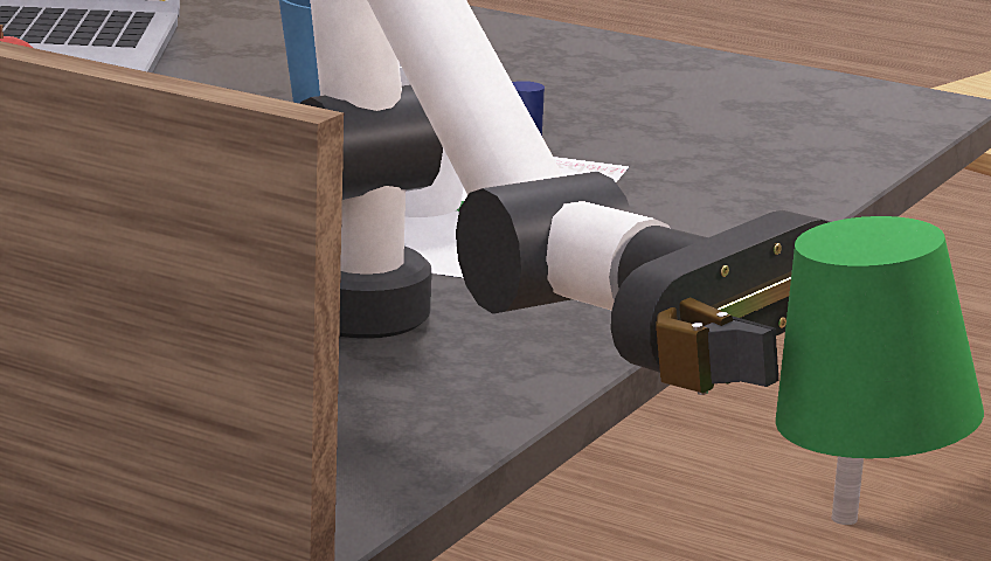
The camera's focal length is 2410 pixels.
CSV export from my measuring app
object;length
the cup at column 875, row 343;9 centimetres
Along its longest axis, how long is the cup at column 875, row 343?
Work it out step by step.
True span ≈ 9.0 cm (as stated)
So the length is 9.0 cm.
